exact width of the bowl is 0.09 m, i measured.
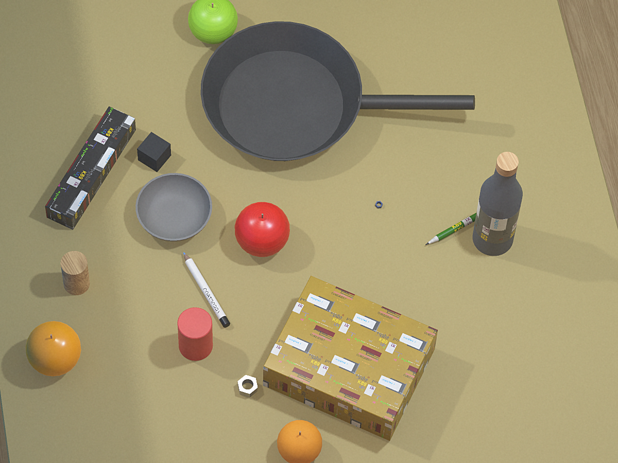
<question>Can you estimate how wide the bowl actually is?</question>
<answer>0.09 m</answer>
